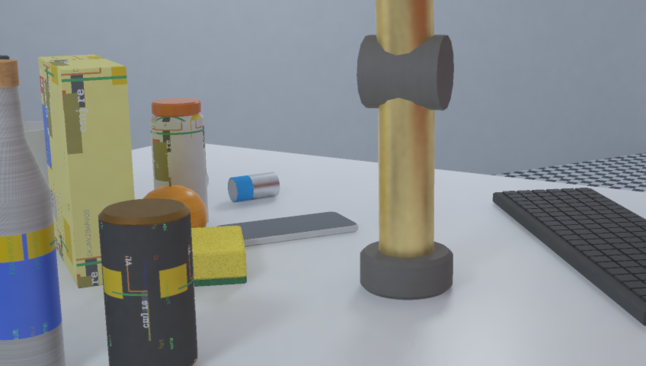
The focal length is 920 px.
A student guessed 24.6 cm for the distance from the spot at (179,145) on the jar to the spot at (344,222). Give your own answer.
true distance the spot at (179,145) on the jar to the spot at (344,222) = 20.8 cm
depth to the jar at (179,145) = 103.2 cm
